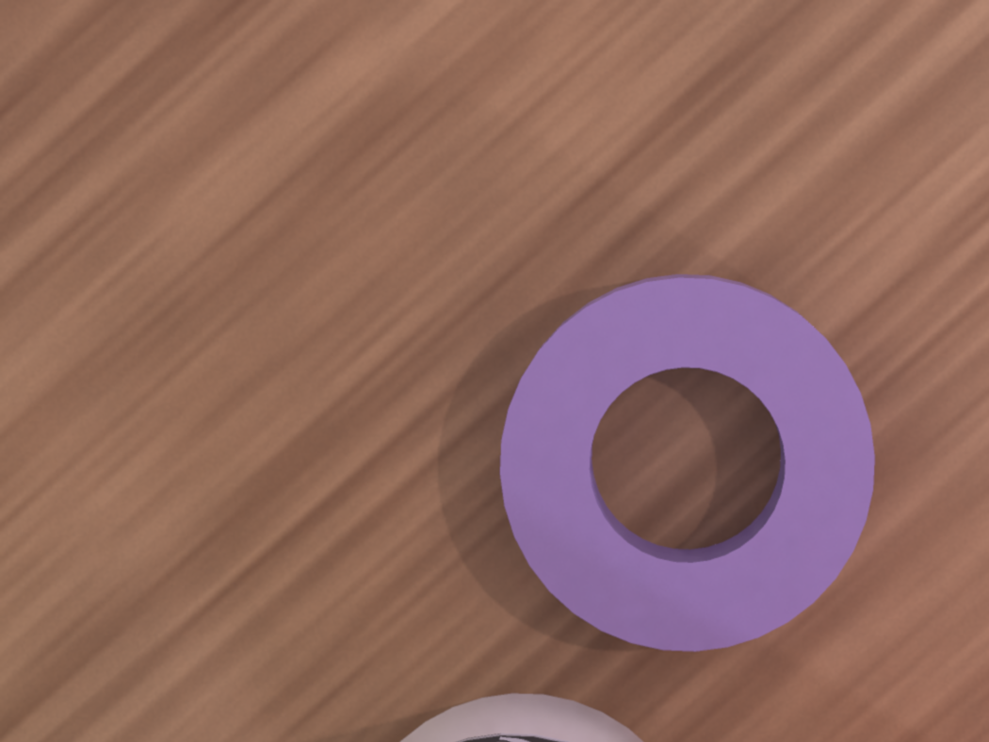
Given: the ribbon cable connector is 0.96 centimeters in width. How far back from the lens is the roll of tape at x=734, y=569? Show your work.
Actual span ≈ 6.1 cm
Edge pixels: (549, 337), (824, 590)
Apparent span = √((824 − 549)² + (590 − 337)²) = 374 px
Focal length ≈ 3260 px
Depth = focal length × actual span / apparent span = 3260 × 6.1 / 374 = 53.2 cm
